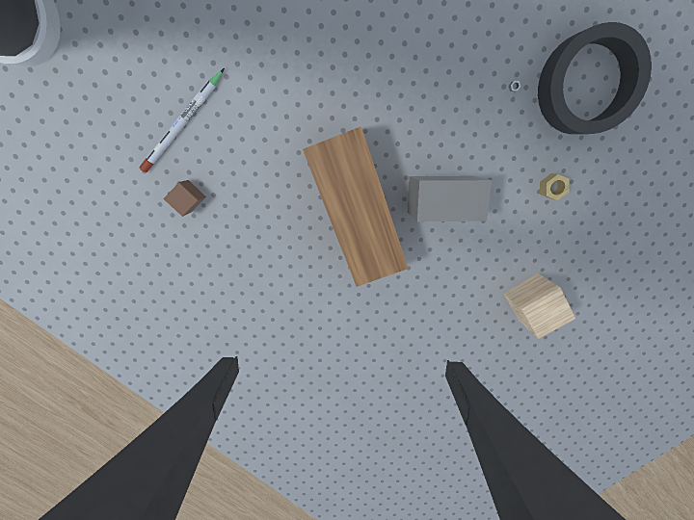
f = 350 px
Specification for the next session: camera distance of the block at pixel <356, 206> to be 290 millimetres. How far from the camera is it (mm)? 350 millimetres
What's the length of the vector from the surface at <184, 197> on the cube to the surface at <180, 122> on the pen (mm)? 77 millimetres
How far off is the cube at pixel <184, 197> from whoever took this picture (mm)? 370 millimetres
